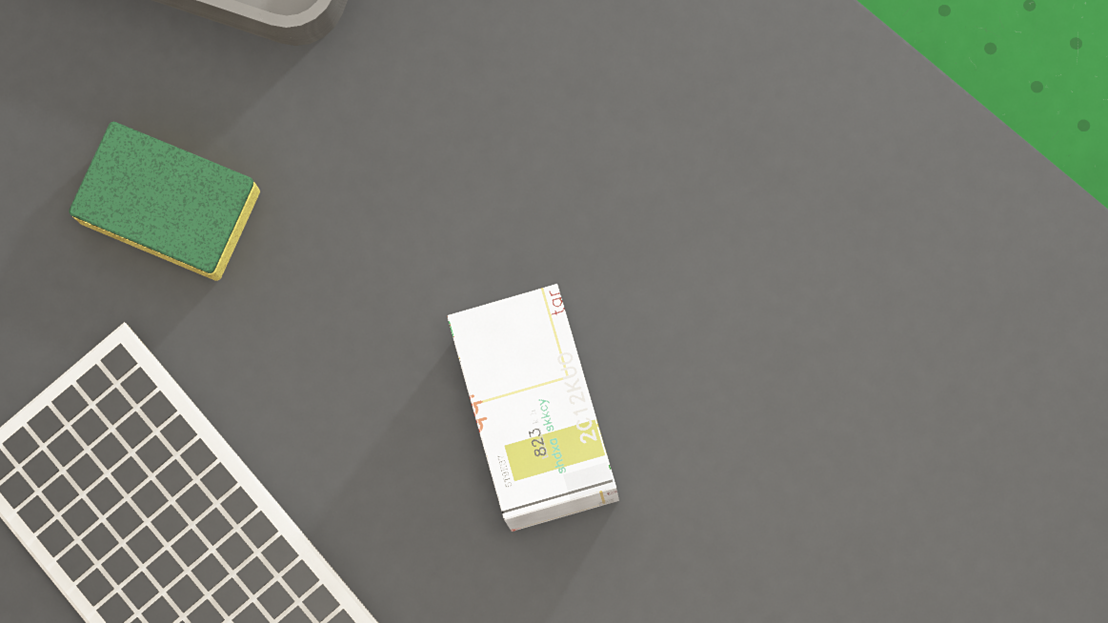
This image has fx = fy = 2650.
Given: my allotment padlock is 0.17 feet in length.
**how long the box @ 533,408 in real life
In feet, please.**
0.4

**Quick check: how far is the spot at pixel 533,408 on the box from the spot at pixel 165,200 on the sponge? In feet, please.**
0.9

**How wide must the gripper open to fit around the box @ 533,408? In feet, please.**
0.2

